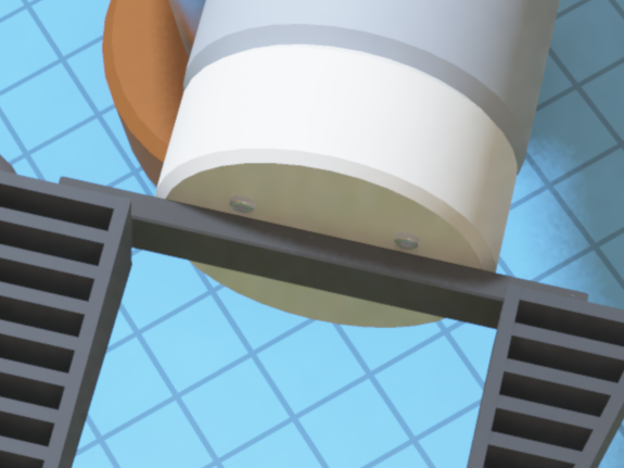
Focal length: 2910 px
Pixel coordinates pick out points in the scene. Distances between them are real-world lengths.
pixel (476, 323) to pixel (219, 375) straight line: 0.287 m.
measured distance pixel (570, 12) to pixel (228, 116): 0.364 m.
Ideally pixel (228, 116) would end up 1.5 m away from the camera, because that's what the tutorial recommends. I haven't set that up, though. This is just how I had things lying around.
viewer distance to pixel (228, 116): 0.58 m.
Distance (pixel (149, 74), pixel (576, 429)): 0.353 m.
